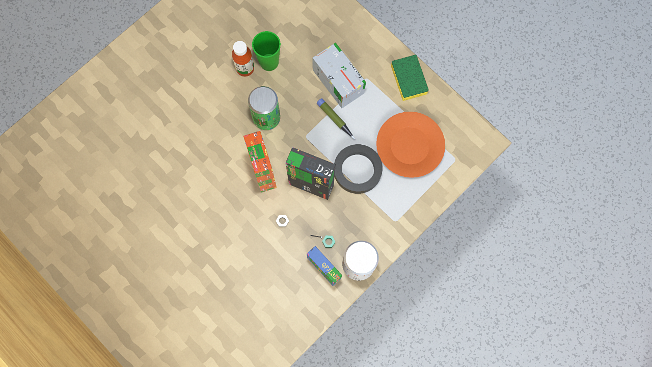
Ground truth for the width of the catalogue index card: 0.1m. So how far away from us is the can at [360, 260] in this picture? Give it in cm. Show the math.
Physical size ≈ 7.2 cm
Edges: (344, 252), (375, 268)
Size in pixels = √((375 - 344)² + (268 - 252)²) = 35 px
Focal length ≈ 710 px
Distance = focal length · physical size / size in pixels = 710 · 7.2 / 35 = 146.1 cm
